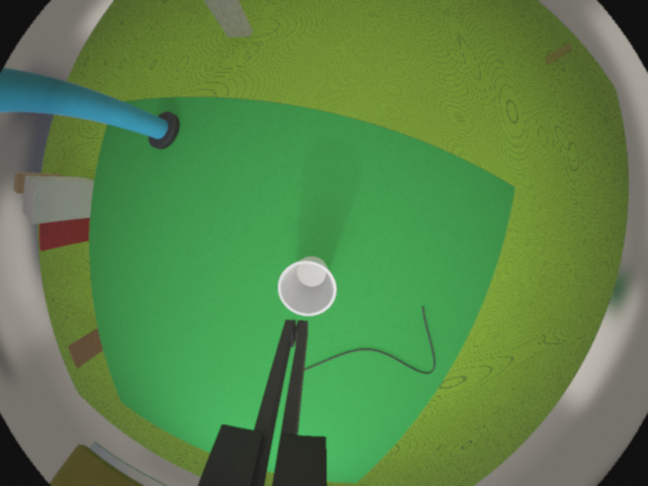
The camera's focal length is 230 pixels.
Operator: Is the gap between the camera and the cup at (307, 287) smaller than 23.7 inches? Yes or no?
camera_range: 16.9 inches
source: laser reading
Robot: yes
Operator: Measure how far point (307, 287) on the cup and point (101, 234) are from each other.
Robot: about 24.7 inches
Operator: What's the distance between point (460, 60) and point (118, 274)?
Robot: about 90.3 inches
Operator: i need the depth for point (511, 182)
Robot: about 49 inches
